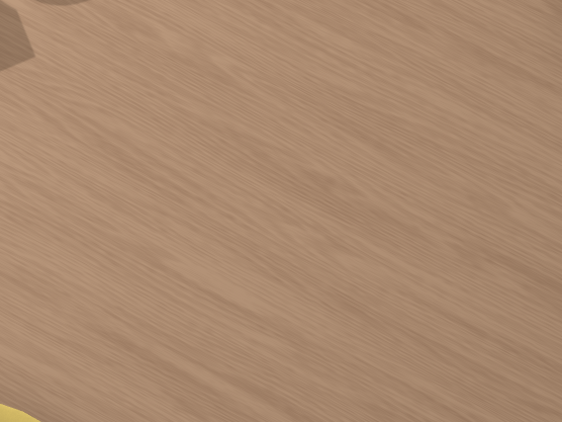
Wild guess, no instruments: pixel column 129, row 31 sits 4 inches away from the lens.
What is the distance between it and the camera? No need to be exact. about 20 inches
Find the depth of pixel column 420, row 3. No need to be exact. about 20 inches
